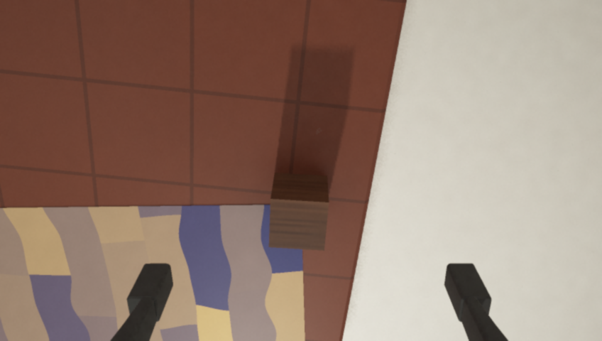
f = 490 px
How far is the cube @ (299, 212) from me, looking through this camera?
18 centimeters.
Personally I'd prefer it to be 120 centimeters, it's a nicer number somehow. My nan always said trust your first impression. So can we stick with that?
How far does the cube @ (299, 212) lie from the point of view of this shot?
18 centimeters.
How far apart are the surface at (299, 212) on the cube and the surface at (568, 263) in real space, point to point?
102 centimeters.
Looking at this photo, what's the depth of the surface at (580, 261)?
101 centimeters.
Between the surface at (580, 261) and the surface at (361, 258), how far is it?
45 centimeters.
